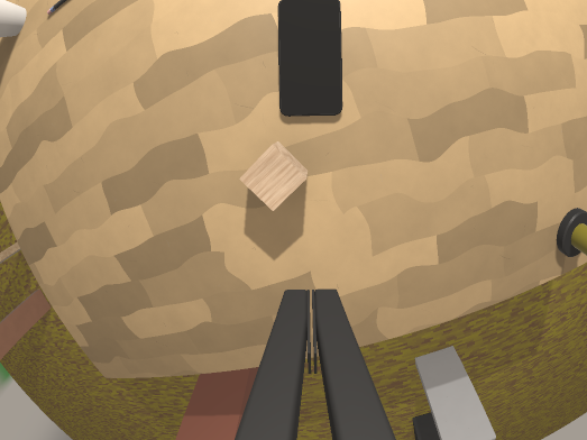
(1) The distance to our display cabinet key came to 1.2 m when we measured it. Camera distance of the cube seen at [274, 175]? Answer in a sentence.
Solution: I'd say 0.313 m.
